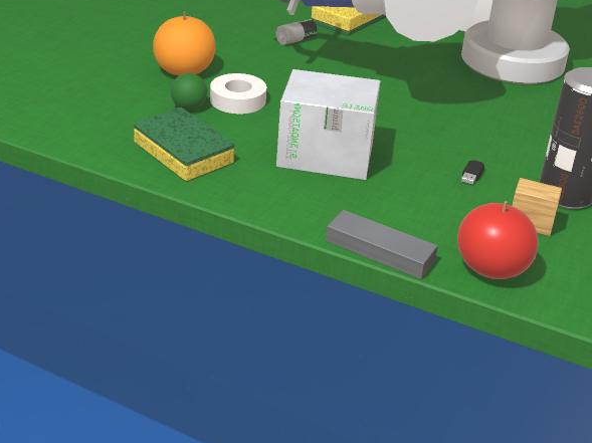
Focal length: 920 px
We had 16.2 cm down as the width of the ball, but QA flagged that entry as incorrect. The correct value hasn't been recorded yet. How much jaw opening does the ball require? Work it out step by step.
Depth ~ 104.8 cm
Opposite edges: (171, 91), (206, 91)
Span in the image = 206 - 171 = 35 px
Actual span = depth * span in the image / focal length = 104.8 * 35 / 920 = 4.0 cm
